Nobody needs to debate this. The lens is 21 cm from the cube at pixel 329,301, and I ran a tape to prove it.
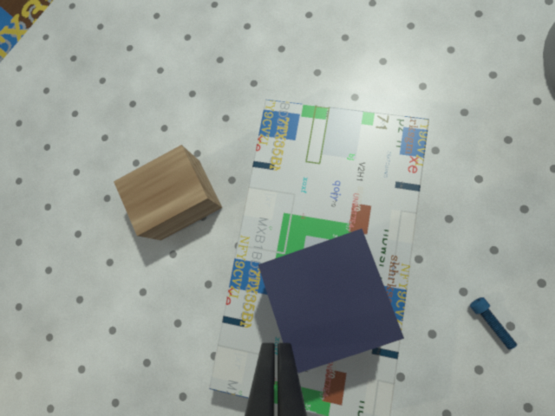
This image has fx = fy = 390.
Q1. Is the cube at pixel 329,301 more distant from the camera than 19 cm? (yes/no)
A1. Yes.

